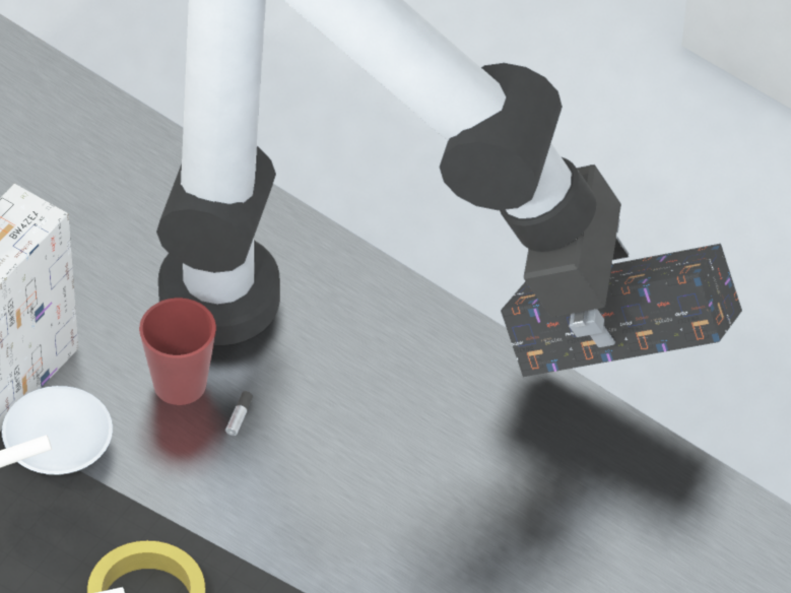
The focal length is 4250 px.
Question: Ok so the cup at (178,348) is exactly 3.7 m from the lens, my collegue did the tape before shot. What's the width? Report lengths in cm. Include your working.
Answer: Distance = 370.0 cm (given)
Endpoints: (144, 351), (211, 351)
Apparent span = 211 − 144 = 67 px
Real span = distance × apparent span ÷ focal length = 370.0 × 67 ÷ 4250 = 5.8 cm
